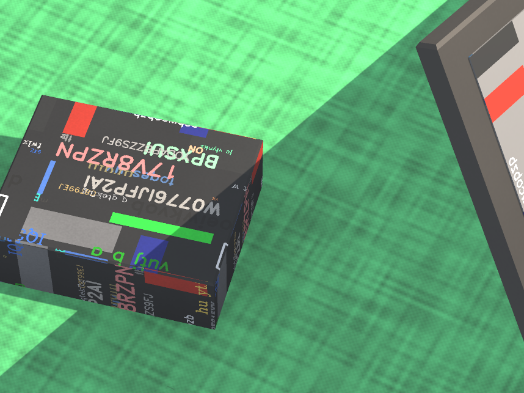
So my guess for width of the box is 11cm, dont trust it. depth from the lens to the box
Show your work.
True span ≈ 8.7 cm
Edges: (3, 182), (245, 236)
Span in the image = √((245 - 3)² + (236 - 182)²) = 248 px
Focal length ≈ 1810 px
Distance from the camera = focal length × true span / span in the image = 1810 × 8.7 / 248 = 63.5 cm
